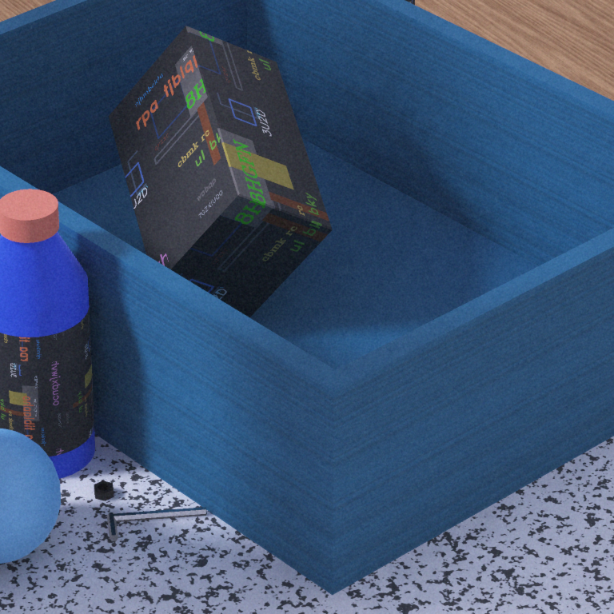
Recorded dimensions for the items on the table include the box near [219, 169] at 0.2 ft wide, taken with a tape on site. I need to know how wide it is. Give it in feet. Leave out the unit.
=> 0.2
